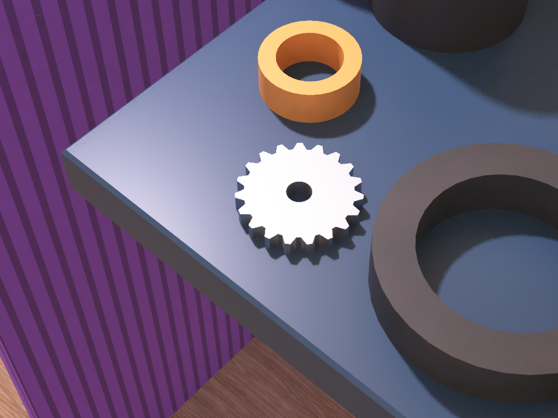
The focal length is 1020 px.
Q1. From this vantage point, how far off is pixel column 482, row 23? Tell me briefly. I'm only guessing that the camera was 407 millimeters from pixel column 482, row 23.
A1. Estimated at 487 millimeters.

